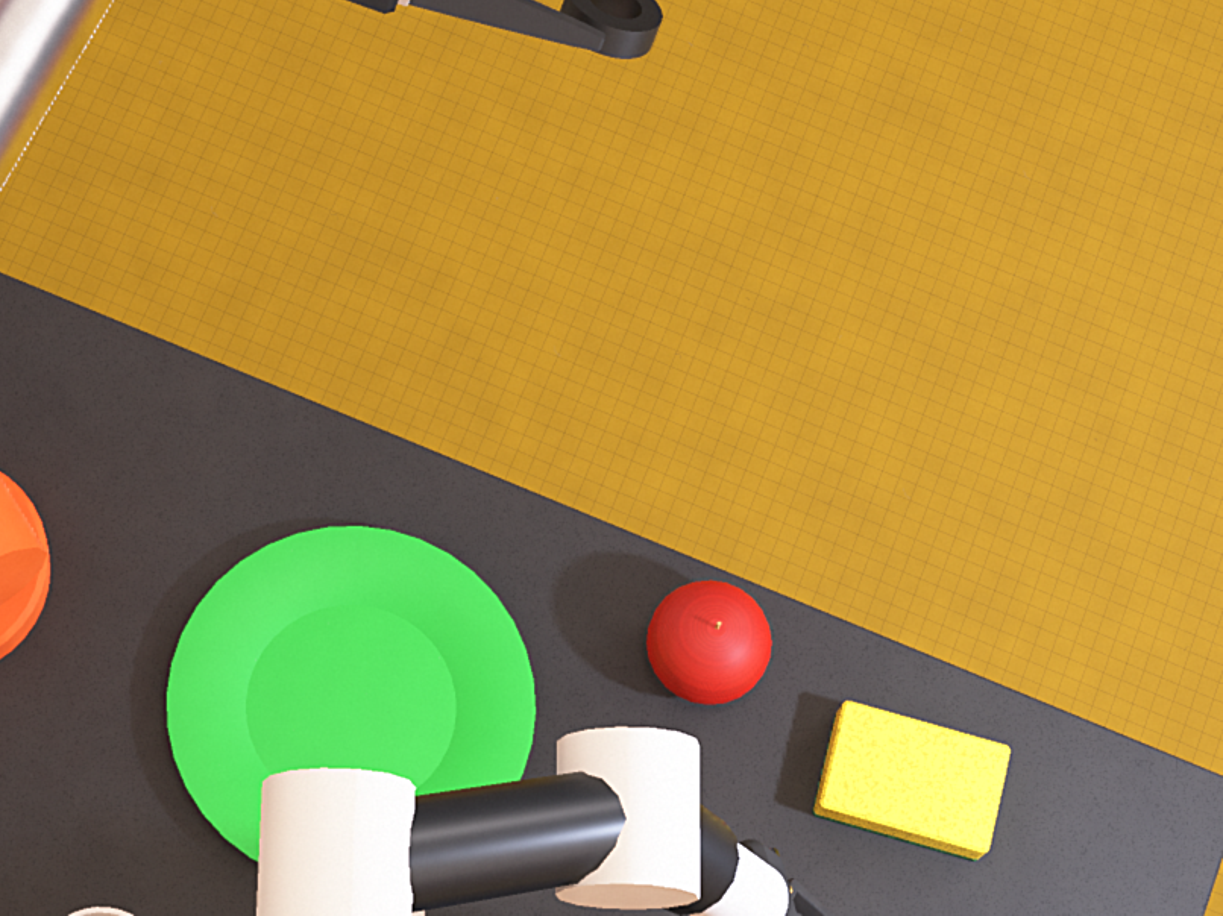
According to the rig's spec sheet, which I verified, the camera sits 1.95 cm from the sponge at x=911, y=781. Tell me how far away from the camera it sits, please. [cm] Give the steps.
1.95 cm can't be right, so I'll go by the picture.
True size ≈ 7.4 cm
Edges: (895, 839), (928, 724)
Apparent size = √((928 − 895)² + (839 − 724)²) = 120 px
Focal length ≈ 3150 px
Depth = focal length × true size ÷ apparent size = 3150 × 7.4 ÷ 120 = 194.2 cm
